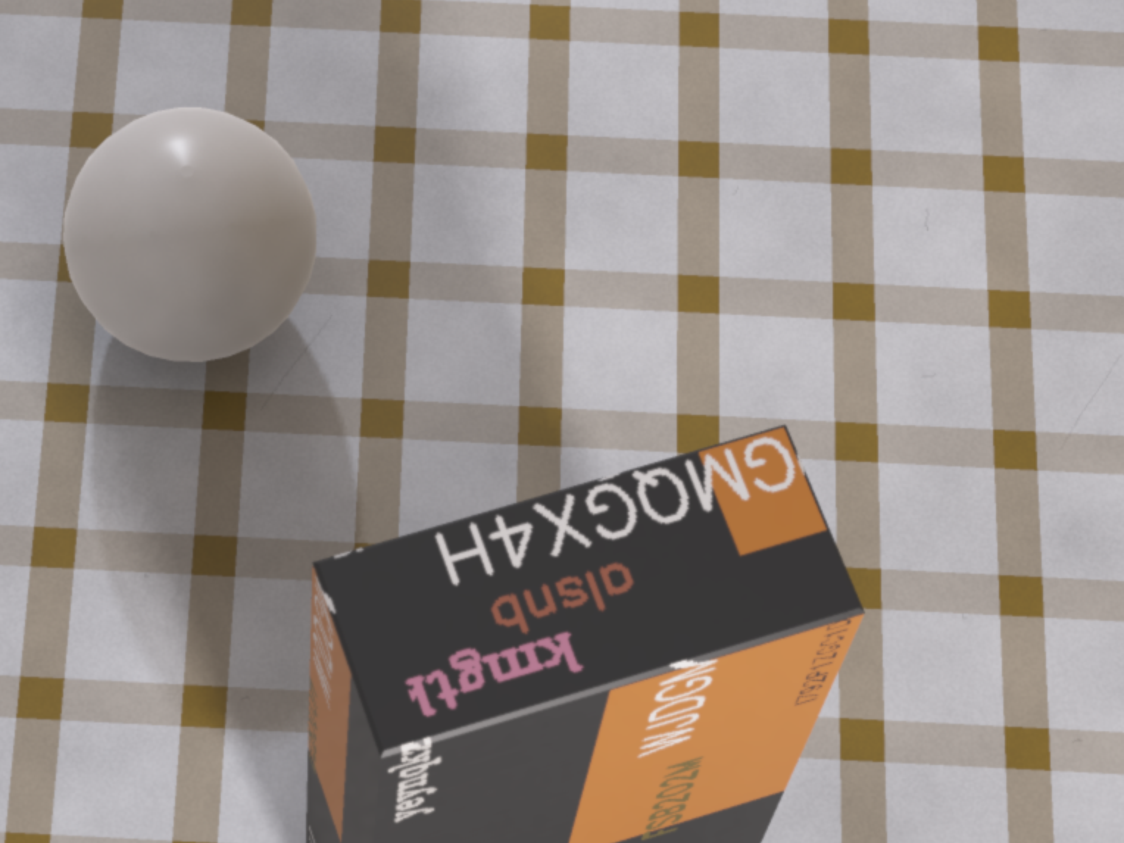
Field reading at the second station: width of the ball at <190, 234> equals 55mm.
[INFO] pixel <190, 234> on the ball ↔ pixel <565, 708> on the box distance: 189mm
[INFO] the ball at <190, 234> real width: 55mm
